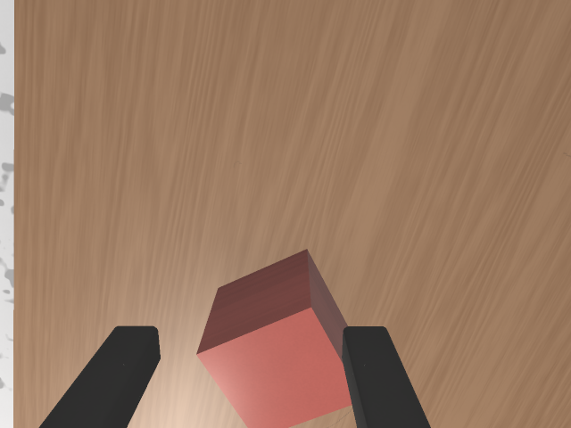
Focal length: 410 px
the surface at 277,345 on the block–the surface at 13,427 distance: 0.162 m
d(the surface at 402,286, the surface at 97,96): 0.138 m
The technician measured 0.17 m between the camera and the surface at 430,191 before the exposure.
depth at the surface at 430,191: 0.17 m
